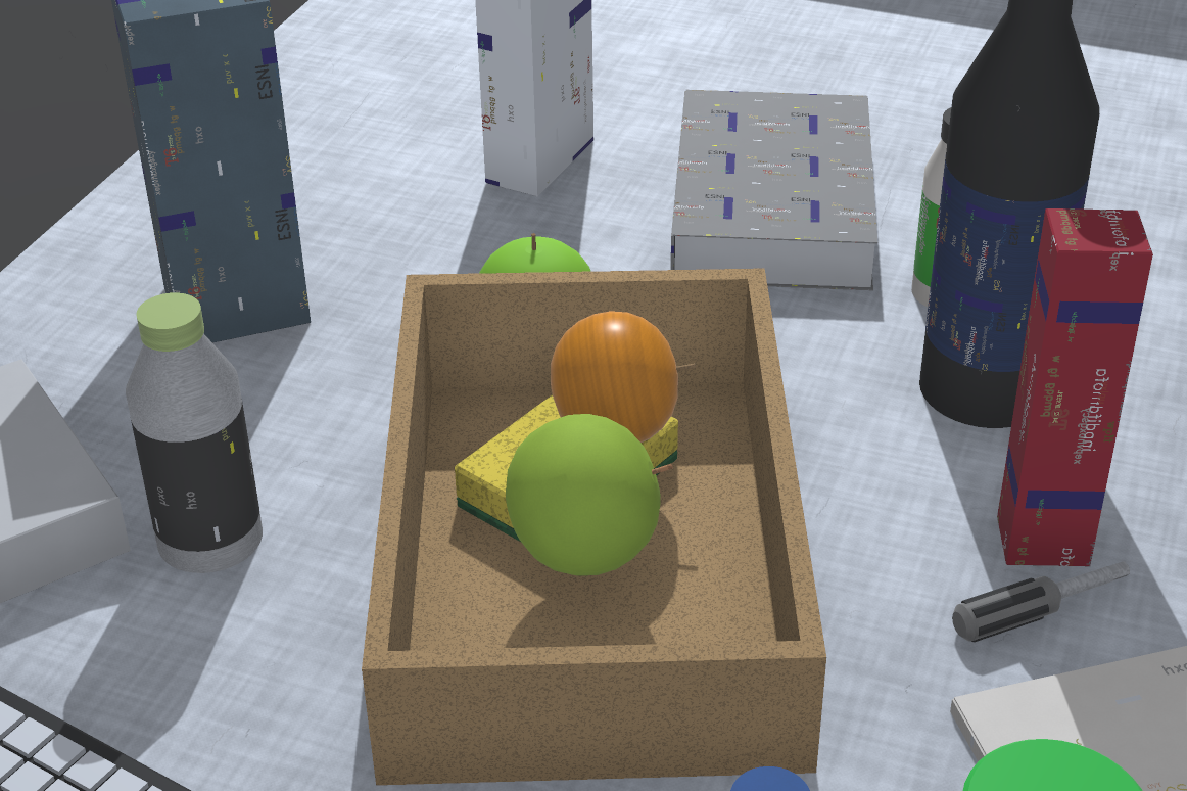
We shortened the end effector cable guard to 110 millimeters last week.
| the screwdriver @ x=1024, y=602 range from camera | 915 millimeters |
